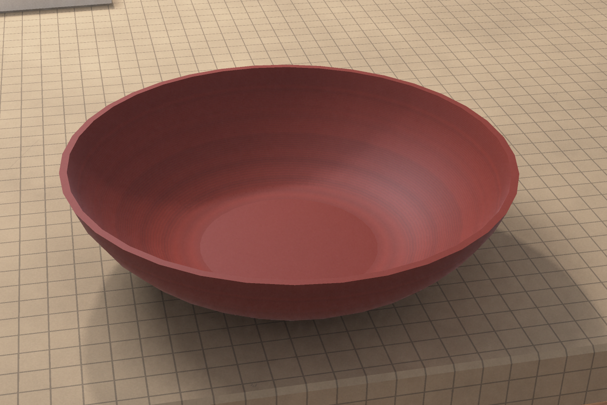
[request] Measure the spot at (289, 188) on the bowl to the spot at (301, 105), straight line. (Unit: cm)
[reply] approx. 4.4 cm
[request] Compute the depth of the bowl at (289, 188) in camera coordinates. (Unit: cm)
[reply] approx. 49.2 cm
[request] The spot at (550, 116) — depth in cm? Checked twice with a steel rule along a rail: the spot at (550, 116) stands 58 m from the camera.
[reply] About 57.5 cm, going by the photo. Is 58 m a typo?
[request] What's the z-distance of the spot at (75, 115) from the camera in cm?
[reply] approx. 56.6 cm
